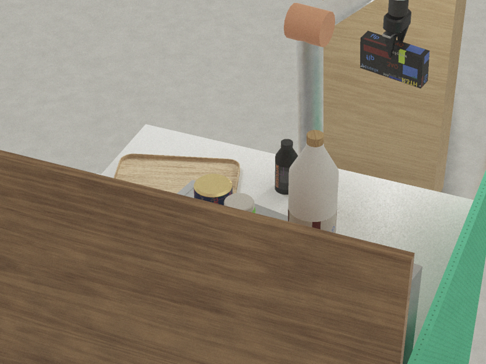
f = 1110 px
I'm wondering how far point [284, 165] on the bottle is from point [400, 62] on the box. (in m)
0.39 metres

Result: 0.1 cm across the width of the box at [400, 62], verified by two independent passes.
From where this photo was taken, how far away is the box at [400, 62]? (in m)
2.77 metres

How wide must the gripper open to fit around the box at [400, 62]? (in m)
That 0.1 cm doesn't fit this picture. I'd estimate 0.1 metres.

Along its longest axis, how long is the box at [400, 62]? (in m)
0.18 metres

